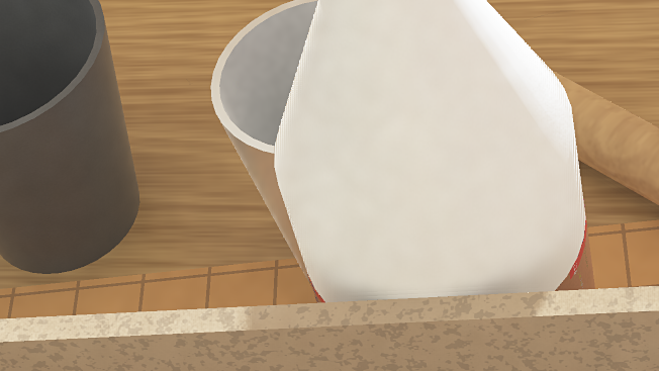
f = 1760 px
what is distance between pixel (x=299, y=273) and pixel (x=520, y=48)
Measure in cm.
25.5 centimeters
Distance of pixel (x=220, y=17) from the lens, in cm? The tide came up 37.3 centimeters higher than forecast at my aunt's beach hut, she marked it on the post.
76.2 centimeters
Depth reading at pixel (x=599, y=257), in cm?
64 centimeters
